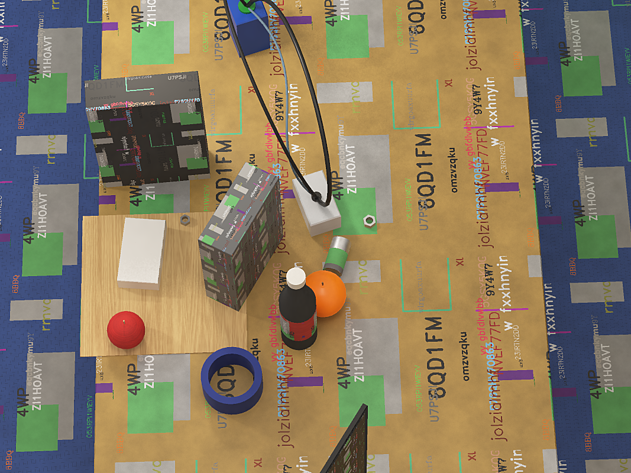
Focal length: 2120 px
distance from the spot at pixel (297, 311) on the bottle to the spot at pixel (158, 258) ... 30 cm.
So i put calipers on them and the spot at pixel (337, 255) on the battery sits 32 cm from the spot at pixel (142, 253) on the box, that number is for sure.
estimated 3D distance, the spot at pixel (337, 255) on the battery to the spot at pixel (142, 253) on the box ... 32 cm.
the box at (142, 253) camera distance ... 347 cm.
